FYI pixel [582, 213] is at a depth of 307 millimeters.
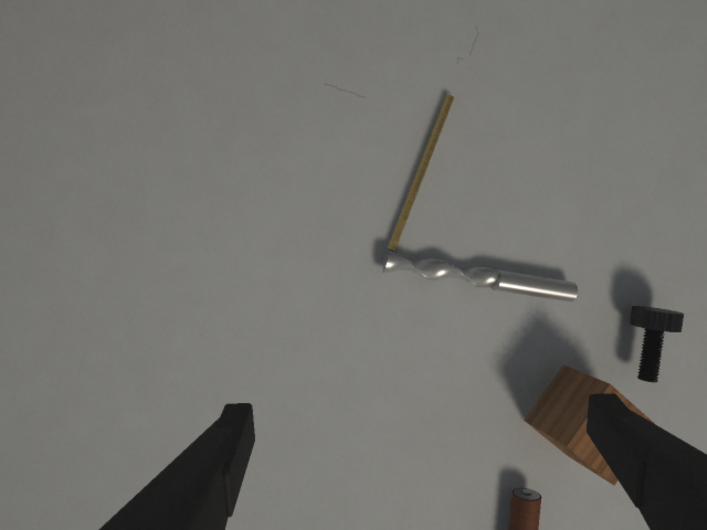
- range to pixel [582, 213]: 307 millimeters.
